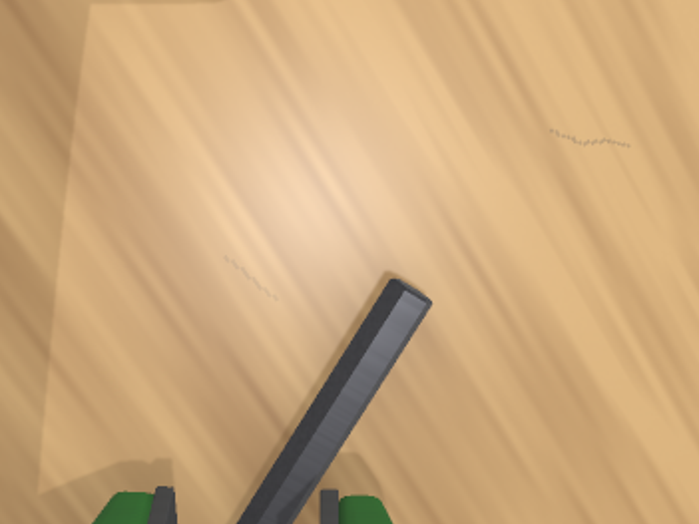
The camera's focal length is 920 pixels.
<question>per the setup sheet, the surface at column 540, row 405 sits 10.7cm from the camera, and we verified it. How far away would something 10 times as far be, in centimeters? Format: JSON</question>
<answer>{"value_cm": 107}</answer>
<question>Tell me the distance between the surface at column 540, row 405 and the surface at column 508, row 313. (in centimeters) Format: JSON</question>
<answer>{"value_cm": 1.2}</answer>
